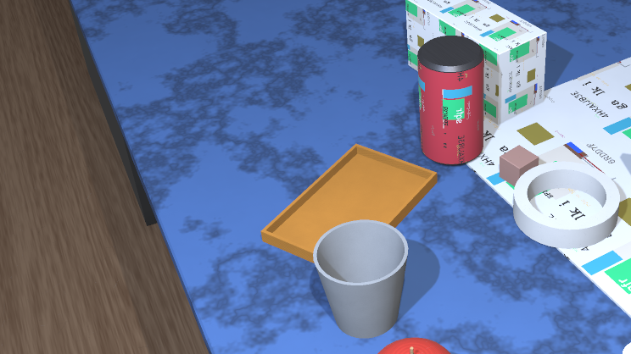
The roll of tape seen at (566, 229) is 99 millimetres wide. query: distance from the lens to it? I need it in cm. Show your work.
True size = 9.9 cm (your figure)
Edges: (513, 205), (618, 205)
Size in the image = 618 - 513 = 105 px
Focal length: about 980 px
Distance = focal length * true size / size in the image = 980 * 9.9 / 105 = 92.4 cm
